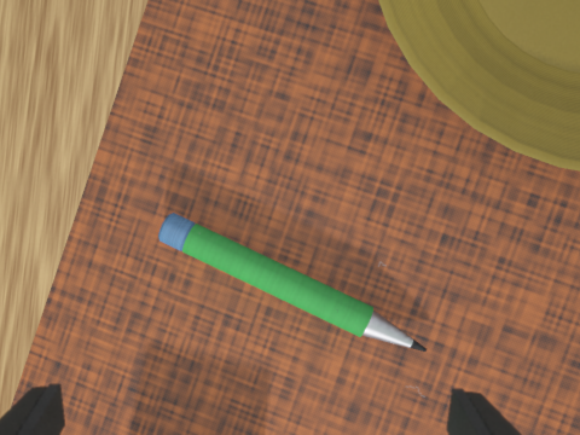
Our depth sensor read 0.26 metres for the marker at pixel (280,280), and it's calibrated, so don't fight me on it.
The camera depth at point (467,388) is 0.27 metres.
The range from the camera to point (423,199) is 0.27 metres.
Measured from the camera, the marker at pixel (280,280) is 0.26 metres away.
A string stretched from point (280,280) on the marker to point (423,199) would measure 0.08 metres.
